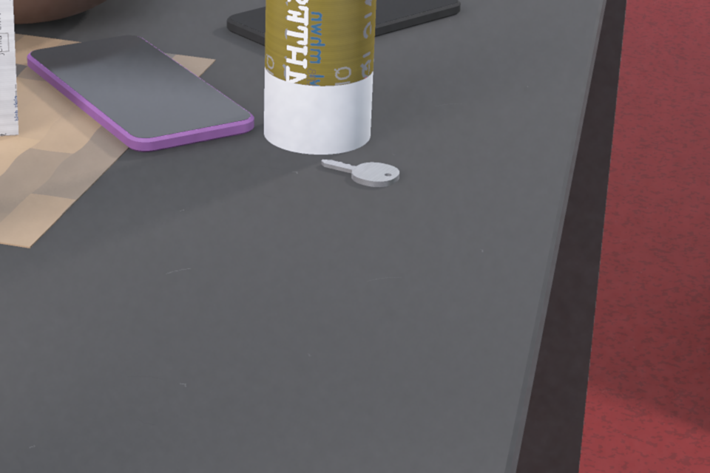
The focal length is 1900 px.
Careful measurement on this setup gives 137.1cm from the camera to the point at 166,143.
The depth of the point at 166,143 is 137.1cm.
